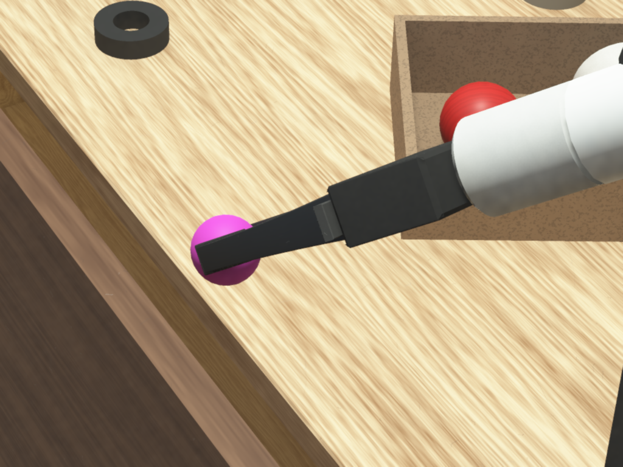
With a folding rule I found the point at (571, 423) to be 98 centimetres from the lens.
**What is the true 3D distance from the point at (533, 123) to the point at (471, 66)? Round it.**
It comes to 52 centimetres.

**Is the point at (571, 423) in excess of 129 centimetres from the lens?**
No

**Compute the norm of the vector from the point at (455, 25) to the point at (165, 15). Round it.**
It comes to 21 centimetres.

